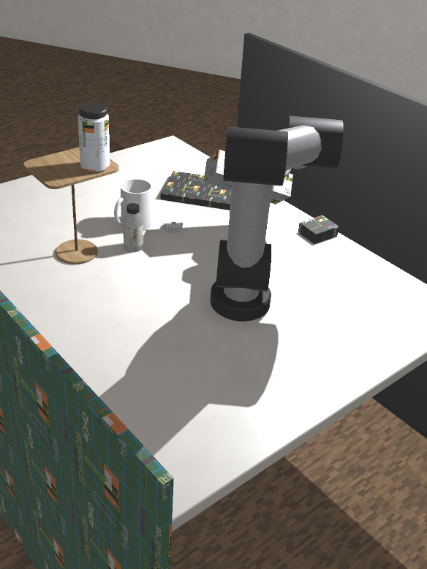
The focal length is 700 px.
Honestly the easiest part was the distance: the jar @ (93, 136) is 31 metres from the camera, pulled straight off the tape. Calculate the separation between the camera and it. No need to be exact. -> That 31 metres doesn't fit this picture. I'd estimate 1.5 metres.
